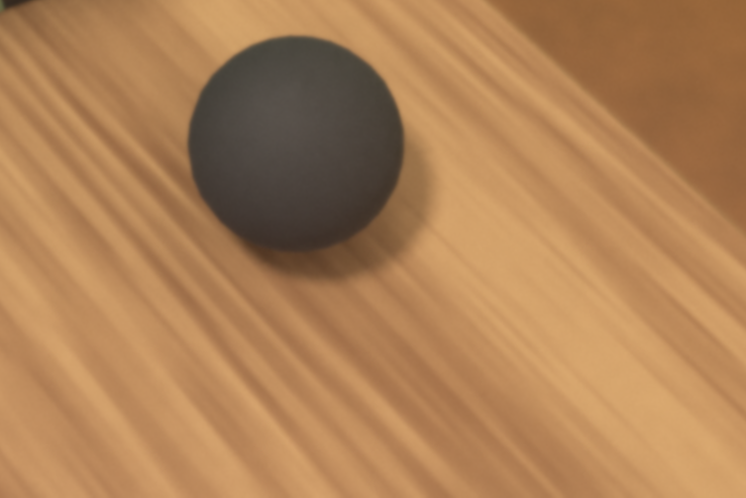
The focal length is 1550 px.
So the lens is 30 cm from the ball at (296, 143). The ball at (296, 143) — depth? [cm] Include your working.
Distance from the camera = 30.0 cm, as given
So the depth is 30.0 cm.
